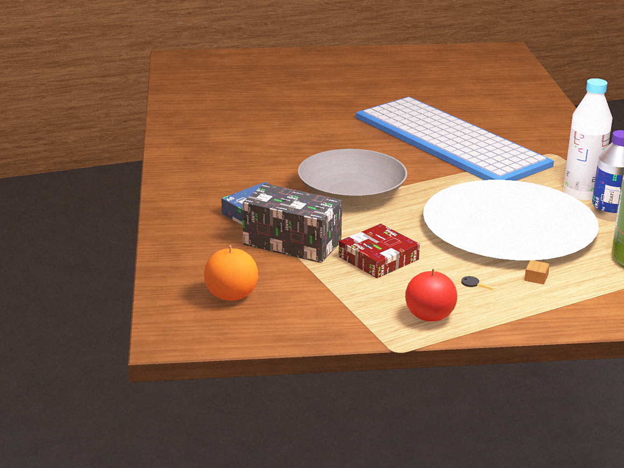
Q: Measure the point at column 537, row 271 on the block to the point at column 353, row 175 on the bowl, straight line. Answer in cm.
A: 41 cm
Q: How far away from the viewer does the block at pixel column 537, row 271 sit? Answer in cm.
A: 156 cm
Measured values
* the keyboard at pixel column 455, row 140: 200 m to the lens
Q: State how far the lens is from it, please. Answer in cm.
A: Roughly 196 cm. The 200 m figure must have the wrong number or unit.
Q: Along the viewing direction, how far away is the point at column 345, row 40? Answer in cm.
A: 396 cm
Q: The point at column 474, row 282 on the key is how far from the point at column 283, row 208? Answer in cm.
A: 29 cm
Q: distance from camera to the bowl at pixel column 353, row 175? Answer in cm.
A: 185 cm
